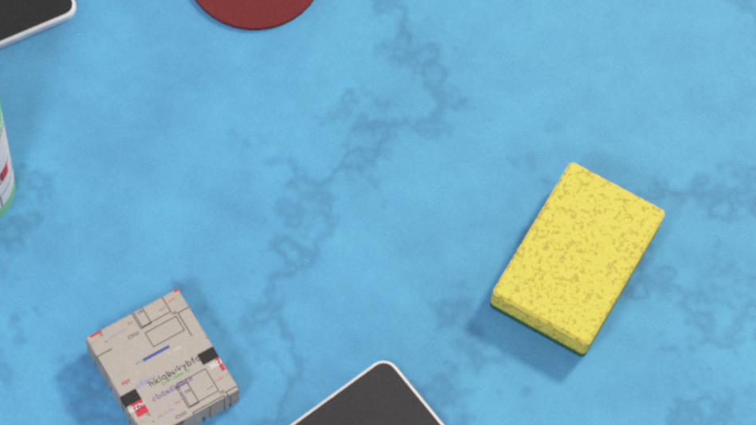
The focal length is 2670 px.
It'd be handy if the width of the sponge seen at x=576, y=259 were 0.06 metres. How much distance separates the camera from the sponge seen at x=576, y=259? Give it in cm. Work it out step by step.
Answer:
Real size ≈ 7.3 cm
Endpoints: (529, 231), (624, 286)
Apparent size = √((624 - 529)² + (286 - 231)²) = 110 px
Depth = focal length × real size / apparent size = 2670 × 7.3 / 110 = 177.2 cm
